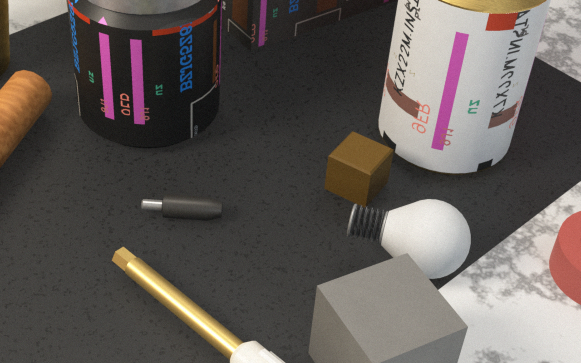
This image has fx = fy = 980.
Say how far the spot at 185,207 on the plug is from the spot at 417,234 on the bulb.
0.116 m
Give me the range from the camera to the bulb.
0.449 m
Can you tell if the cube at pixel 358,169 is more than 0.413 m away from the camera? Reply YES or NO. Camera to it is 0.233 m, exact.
NO
